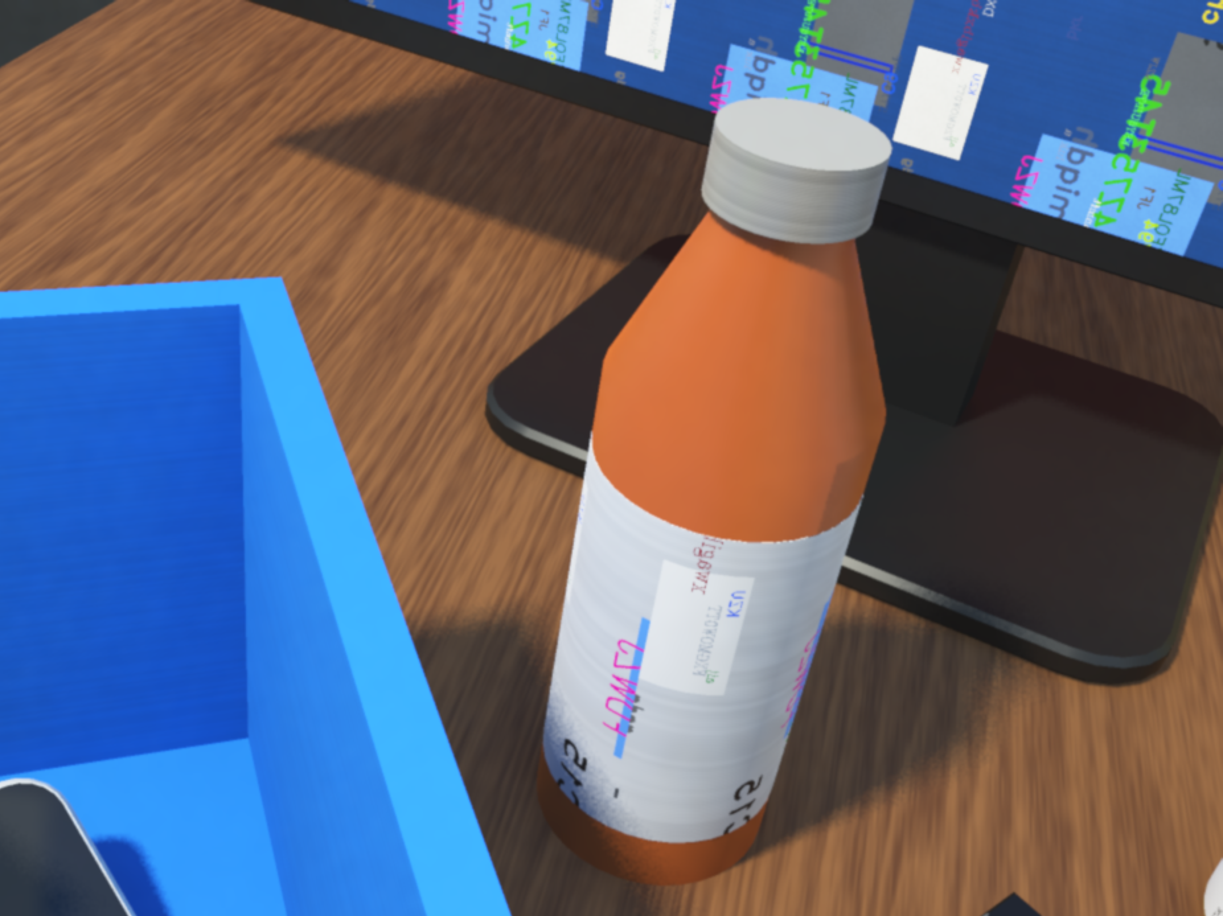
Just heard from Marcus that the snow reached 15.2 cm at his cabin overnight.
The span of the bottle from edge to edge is 5.2 cm.
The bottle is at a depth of 25.3 cm.
